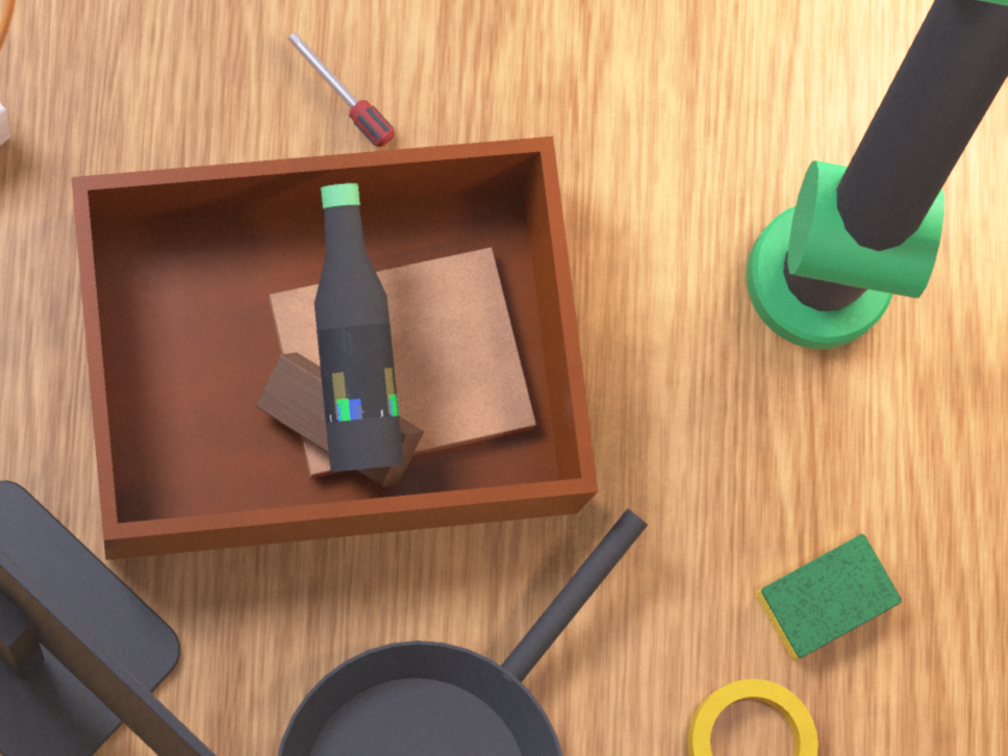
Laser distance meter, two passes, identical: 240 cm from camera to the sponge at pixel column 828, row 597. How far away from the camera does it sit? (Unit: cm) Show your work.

Distance ≈ 240.0 cm, as given
There's nothing to calculate: the depth is 240.0 cm.
